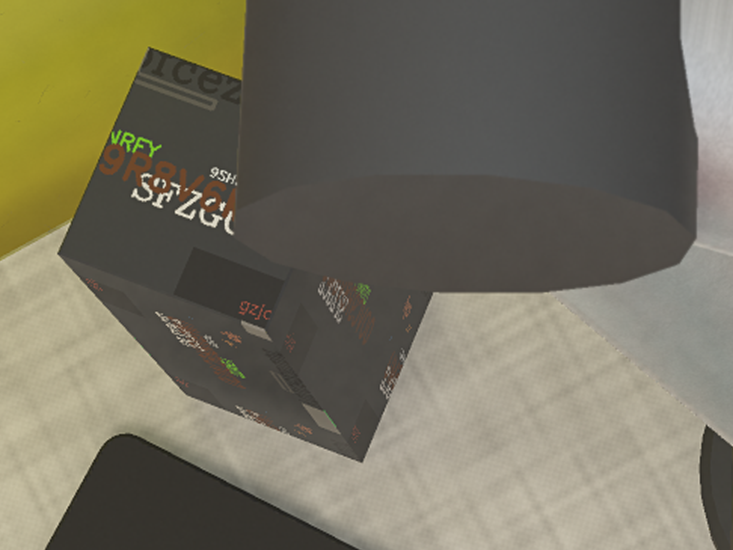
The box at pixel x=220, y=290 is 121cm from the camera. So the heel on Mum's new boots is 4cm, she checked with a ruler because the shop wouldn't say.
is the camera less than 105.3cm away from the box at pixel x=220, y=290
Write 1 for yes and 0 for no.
0

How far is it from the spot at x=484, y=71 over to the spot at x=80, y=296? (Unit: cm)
Measured in 3D, the distance from the spot at x=484, y=71 to the spot at x=80, y=296 is 75.2cm.

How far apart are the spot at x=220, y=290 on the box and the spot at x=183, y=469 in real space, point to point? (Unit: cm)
The vector from the spot at x=220, y=290 on the box to the spot at x=183, y=469 has a length of 24.8cm.

